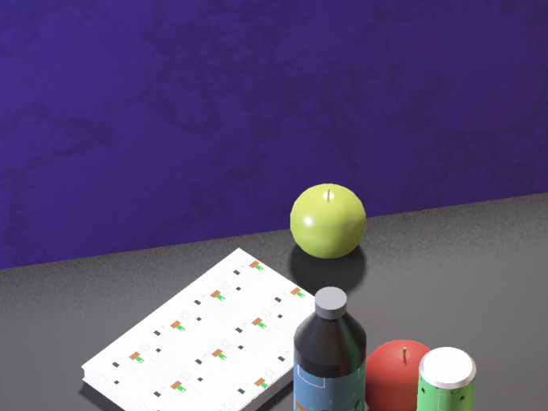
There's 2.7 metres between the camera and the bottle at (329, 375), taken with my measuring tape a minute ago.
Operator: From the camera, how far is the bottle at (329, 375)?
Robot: 2.7 metres.
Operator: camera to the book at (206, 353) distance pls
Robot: 2.89 metres.
